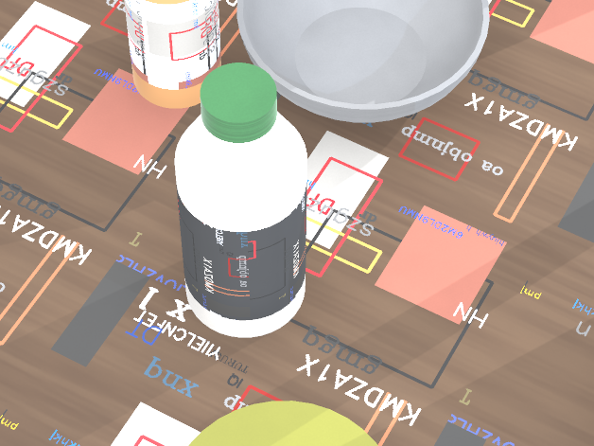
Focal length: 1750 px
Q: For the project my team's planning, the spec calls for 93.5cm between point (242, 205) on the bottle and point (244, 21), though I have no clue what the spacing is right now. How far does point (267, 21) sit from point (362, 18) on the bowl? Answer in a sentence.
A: Taking depth into account, point (362, 18) on the bowl and point (267, 21) are 5.2cm apart.
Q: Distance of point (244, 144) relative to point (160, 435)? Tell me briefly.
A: From point (160, 435) to point (244, 144) it is 14.5cm.
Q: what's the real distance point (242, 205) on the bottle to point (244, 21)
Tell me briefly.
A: Point (242, 205) on the bottle and point (244, 21) are 16.5cm apart.
